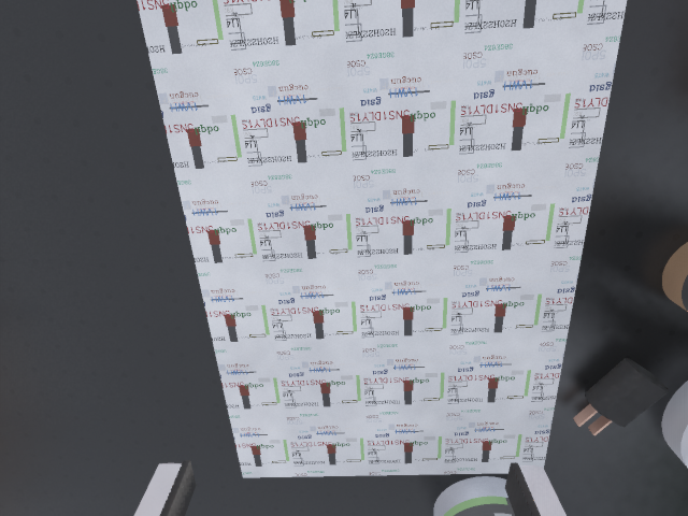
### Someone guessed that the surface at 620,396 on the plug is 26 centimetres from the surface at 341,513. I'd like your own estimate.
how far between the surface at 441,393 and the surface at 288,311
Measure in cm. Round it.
11 centimetres

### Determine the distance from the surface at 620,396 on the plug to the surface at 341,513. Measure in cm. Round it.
21 centimetres

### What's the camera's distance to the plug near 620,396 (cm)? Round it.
24 centimetres

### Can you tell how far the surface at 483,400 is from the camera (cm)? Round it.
26 centimetres

